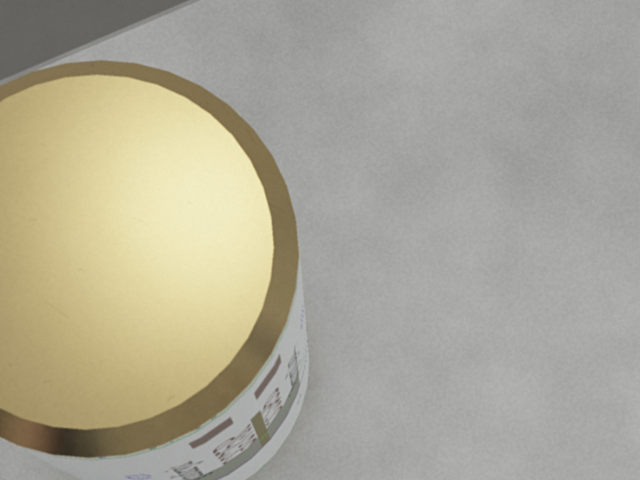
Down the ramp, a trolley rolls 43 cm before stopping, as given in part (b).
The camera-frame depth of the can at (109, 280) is 24.4 cm.
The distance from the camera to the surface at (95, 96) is 25.1 cm.
